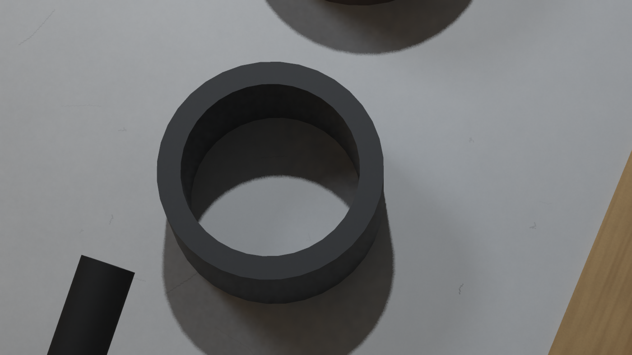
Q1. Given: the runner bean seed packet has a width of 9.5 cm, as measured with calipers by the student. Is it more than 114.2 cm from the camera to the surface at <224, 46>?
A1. no

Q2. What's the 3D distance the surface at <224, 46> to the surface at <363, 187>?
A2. A straight line from the surface at <224, 46> to the surface at <363, 187> would be 11.4 cm long.

